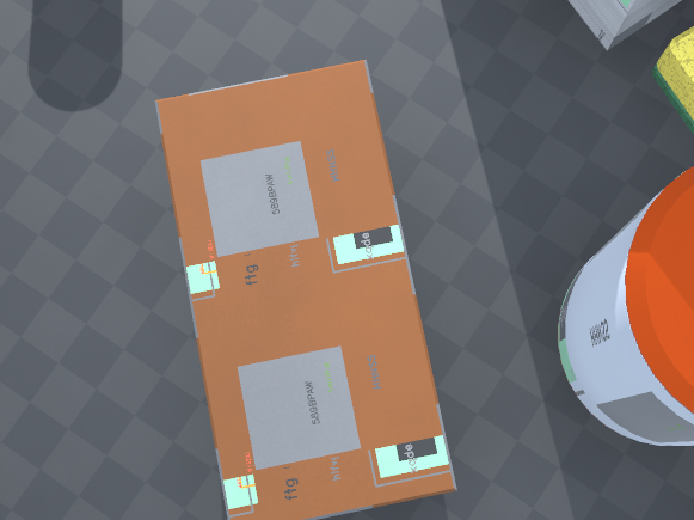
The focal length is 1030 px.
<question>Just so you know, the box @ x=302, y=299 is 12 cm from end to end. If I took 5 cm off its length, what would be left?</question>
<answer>7 cm</answer>
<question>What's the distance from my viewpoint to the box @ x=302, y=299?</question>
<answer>about 27.5 cm</answer>
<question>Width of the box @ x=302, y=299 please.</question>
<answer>about 6 cm</answer>
